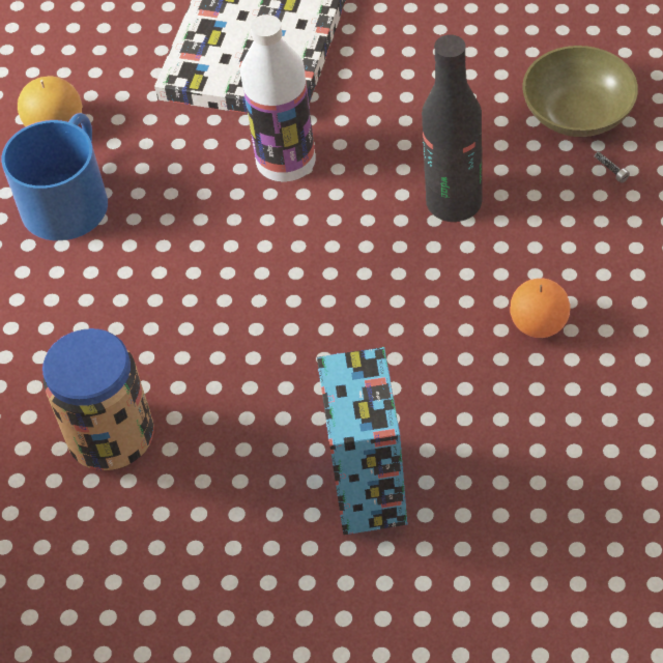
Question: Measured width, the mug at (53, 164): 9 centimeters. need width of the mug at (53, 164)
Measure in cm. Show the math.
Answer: Physical size = 9.0 cm (your figure)
There's nothing to calculate: the width is 9.0 cm.
